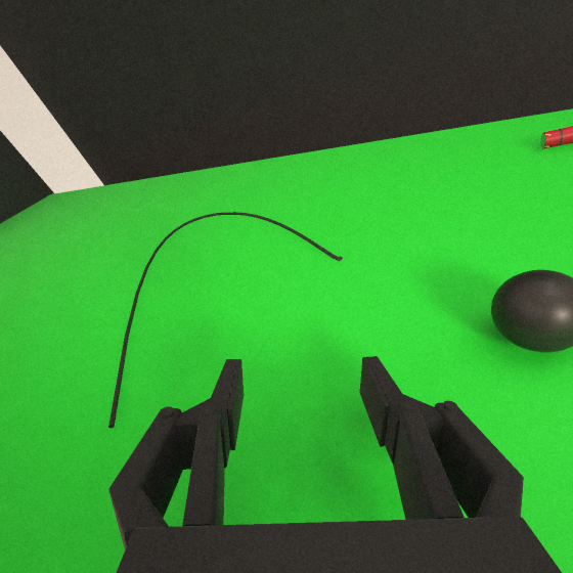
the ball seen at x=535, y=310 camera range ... 13.9 cm.
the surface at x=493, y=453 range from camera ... 9.5 cm.
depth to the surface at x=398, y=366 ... 18 cm.
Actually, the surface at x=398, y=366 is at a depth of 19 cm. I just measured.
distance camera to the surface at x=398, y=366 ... 19 cm.
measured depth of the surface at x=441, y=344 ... 19.1 cm.
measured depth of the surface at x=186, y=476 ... 18.5 cm.
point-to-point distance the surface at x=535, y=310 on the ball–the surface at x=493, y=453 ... 8.1 cm.
